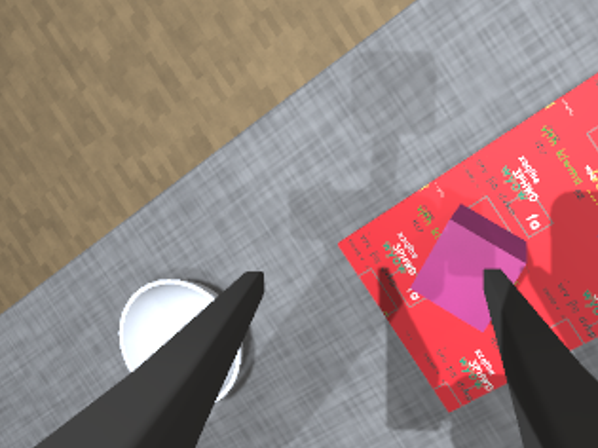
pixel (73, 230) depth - 165.3cm
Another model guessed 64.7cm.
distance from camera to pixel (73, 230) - 165.3cm
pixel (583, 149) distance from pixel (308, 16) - 107.9cm
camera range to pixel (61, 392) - 48.1cm
